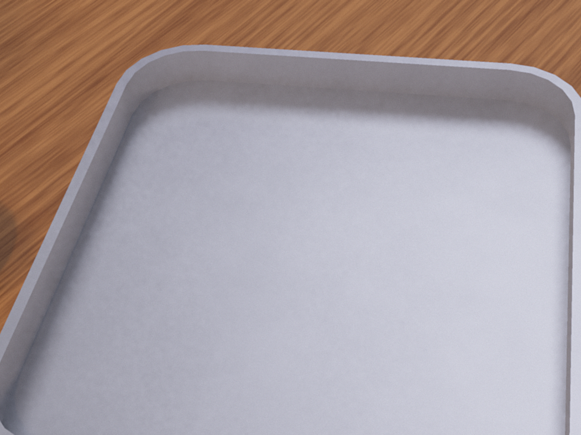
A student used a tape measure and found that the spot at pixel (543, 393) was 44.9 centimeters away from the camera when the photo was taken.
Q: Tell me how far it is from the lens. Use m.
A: 0.449 m.
